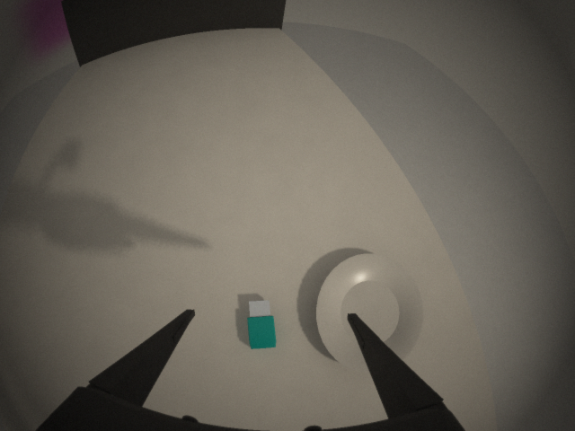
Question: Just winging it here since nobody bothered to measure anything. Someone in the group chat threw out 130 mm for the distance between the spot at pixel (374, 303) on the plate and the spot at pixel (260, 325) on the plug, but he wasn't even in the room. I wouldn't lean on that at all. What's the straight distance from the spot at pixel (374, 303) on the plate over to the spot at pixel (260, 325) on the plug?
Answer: 134 mm

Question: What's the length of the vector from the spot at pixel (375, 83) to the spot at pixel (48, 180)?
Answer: 2828 mm

